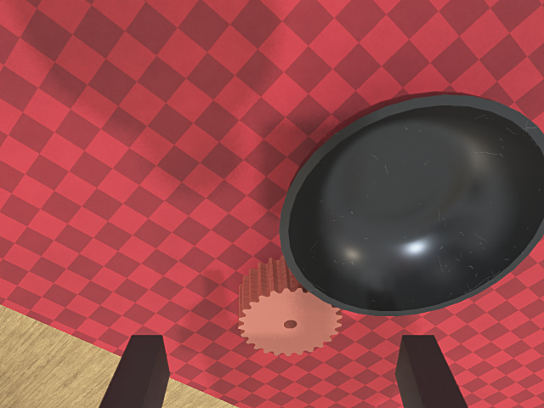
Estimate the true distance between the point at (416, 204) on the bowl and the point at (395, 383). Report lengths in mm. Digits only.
128
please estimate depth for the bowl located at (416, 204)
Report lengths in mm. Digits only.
176
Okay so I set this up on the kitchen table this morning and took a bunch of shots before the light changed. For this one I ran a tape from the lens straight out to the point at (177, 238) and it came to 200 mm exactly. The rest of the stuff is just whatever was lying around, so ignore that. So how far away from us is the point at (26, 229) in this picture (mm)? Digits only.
193
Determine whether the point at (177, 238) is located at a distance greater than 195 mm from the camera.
Yes.
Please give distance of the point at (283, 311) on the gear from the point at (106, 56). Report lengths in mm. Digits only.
123
